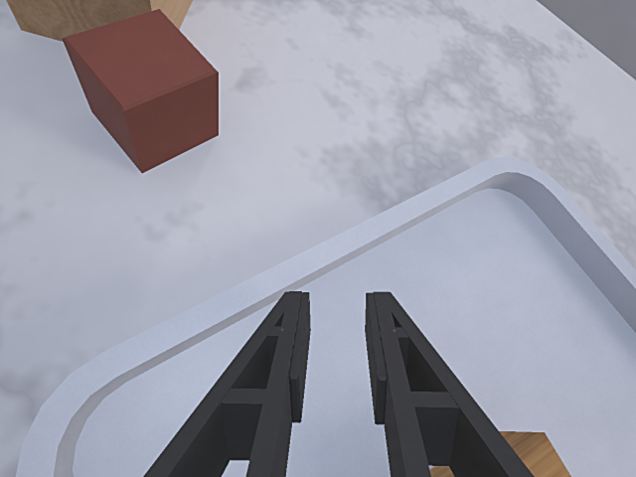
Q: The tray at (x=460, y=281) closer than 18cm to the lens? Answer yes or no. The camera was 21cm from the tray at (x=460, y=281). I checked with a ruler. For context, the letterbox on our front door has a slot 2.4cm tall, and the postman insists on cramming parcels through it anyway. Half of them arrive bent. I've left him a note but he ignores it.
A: no
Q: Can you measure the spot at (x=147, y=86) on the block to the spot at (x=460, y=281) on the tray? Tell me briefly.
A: It comes to 18cm.
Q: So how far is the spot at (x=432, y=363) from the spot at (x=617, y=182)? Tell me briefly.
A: It comes to 28cm.
